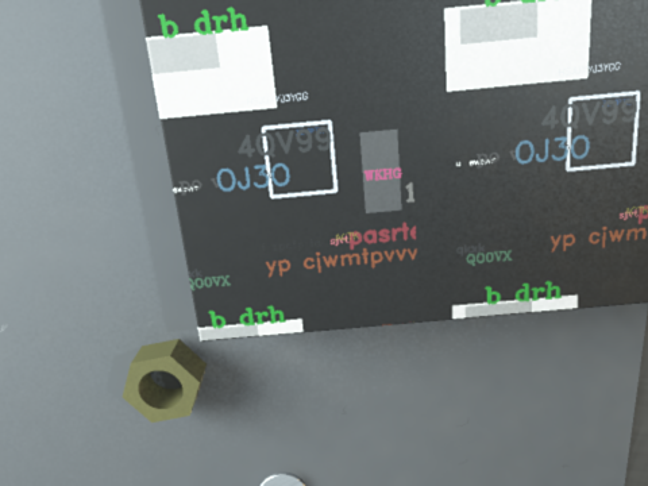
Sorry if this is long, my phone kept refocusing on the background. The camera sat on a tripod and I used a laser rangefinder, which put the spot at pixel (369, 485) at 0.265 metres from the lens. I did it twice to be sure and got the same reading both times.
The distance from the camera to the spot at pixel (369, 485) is 0.265 metres.
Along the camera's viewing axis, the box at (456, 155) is 0.191 metres out.
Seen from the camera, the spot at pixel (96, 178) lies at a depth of 0.221 metres.
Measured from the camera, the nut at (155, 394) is 0.242 metres away.
